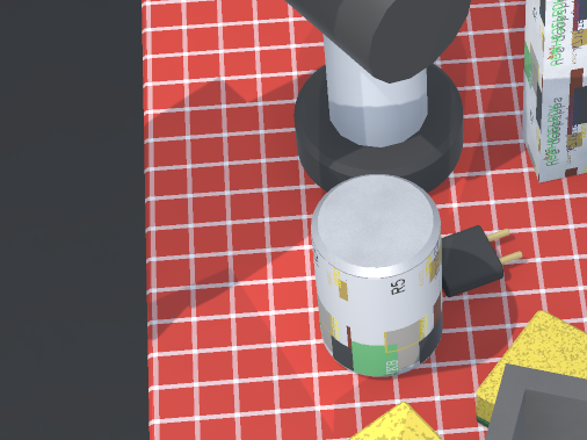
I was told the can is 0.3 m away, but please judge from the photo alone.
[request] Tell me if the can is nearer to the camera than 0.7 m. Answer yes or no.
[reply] no
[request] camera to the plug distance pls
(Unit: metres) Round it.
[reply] around 1.4 m
